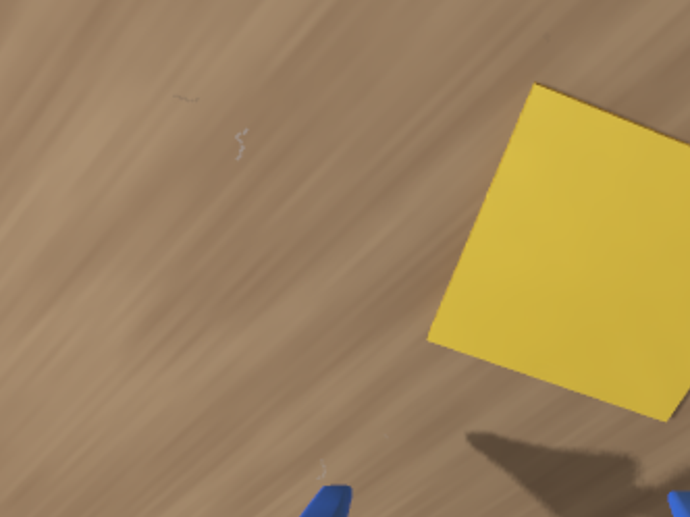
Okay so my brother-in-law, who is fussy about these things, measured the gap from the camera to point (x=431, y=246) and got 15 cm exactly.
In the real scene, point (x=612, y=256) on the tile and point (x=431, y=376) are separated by 6 cm, point to point.
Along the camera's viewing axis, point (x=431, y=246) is 15 cm out.
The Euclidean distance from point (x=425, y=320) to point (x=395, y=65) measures 6 cm.
